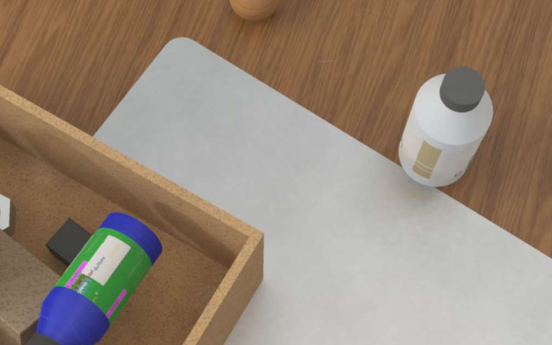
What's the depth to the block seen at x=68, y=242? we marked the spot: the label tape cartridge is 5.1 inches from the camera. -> ~30.1 inches
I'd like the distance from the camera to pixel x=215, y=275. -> ~30.9 inches
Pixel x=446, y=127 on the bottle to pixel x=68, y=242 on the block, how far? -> ~11.6 inches
